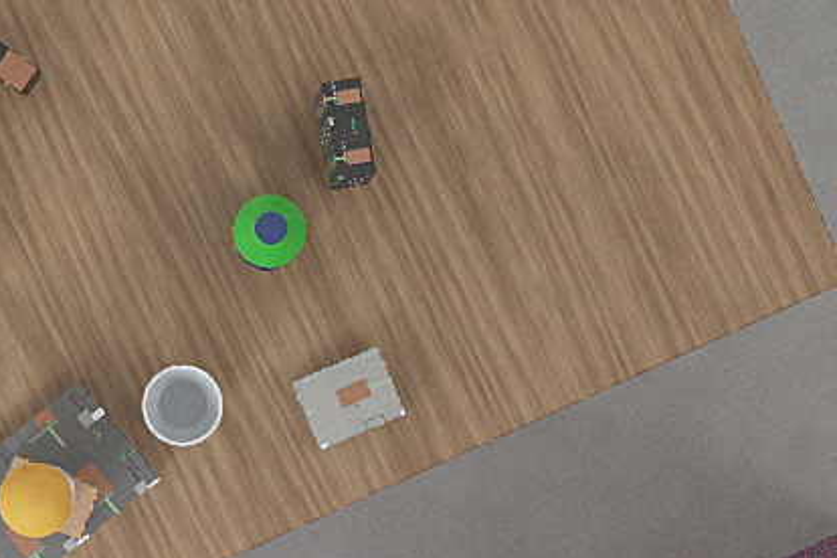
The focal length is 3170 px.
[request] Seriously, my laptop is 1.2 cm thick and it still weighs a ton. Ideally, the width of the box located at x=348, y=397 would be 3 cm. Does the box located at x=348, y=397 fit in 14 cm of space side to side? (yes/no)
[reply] Yes
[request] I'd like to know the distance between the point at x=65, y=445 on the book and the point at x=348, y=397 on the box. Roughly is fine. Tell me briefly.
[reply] It's about 28 cm.
